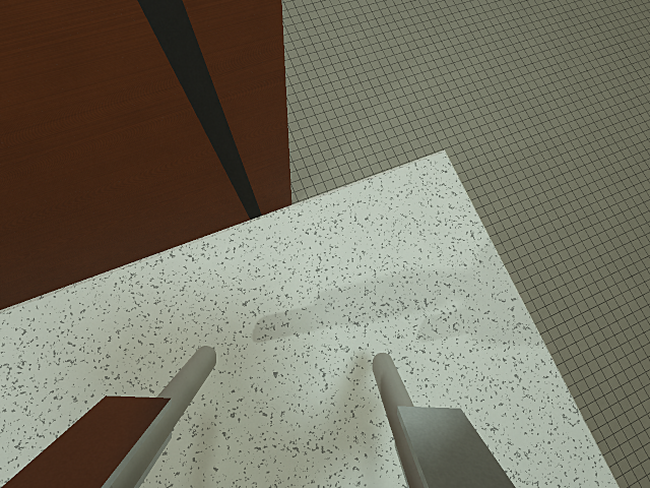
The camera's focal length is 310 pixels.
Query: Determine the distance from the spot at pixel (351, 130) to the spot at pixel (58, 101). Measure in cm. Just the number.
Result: 96.3
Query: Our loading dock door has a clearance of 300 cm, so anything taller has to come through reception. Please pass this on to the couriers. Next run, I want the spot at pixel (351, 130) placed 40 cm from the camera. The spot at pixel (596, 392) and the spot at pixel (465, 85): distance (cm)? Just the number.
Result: 124.3
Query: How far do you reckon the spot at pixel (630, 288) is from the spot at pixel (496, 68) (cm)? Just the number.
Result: 101.7
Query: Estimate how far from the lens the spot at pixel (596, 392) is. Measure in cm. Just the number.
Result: 106.4
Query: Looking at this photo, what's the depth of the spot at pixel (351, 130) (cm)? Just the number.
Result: 119.6
